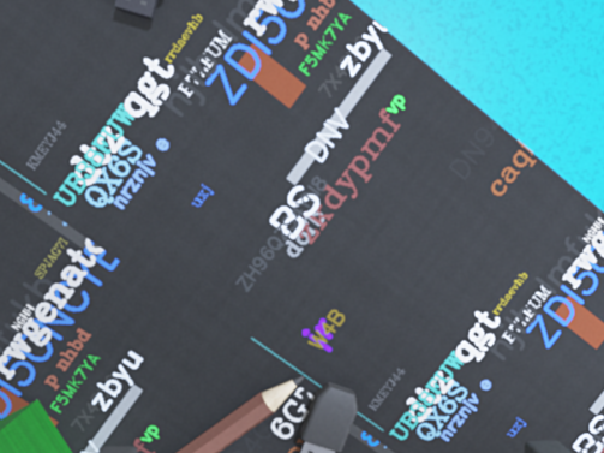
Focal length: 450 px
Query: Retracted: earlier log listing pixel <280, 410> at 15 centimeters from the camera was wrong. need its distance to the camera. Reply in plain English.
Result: Approximately 19.5 centimeters.
